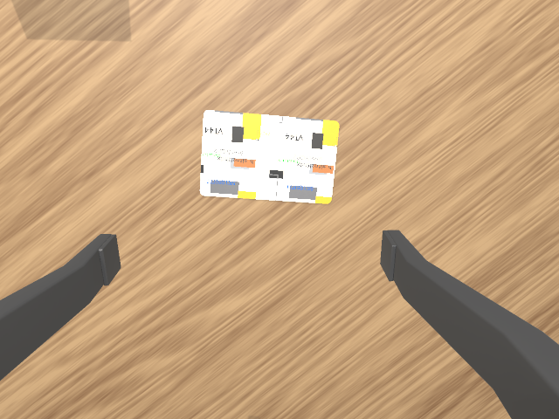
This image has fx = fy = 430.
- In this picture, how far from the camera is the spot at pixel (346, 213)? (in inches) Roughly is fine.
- 11 in.
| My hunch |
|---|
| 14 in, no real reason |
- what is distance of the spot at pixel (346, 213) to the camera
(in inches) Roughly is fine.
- 11 in.
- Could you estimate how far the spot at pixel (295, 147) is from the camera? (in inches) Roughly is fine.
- 11 in.
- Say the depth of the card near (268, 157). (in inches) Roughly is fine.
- 11 in.
